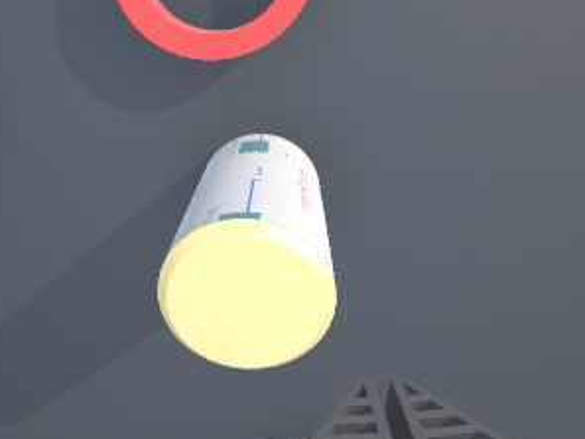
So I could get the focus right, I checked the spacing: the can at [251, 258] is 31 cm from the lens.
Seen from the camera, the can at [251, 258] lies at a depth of 31 cm.
